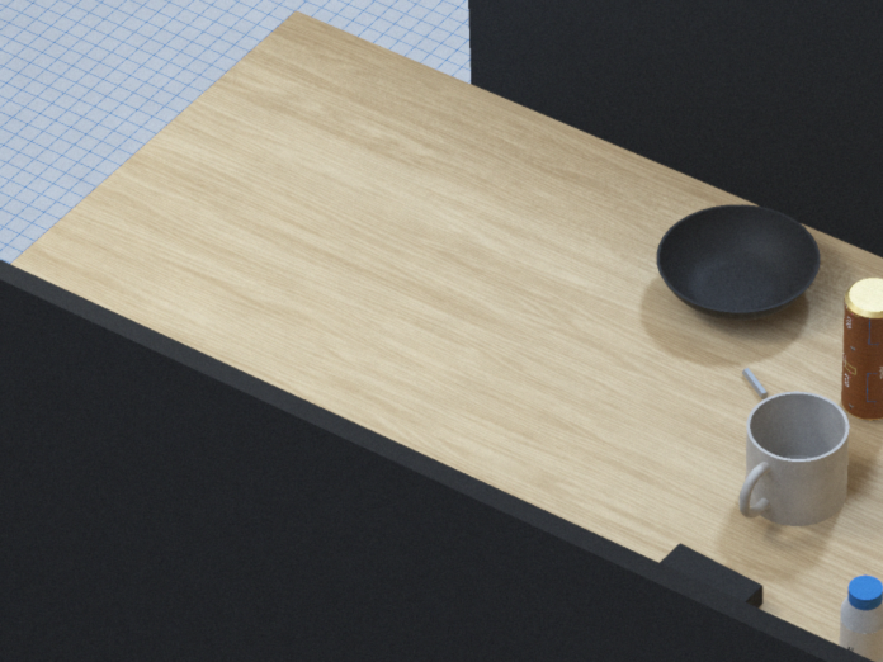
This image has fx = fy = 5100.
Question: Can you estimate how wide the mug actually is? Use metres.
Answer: It's about 0.09 metres across.

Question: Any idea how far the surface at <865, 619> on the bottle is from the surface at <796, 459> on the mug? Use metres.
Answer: roughly 0.19 metres

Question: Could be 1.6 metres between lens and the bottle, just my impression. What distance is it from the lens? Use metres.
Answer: Its depth is about 4.4 metres.

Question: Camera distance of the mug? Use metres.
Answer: Maybe 4.52 metres.

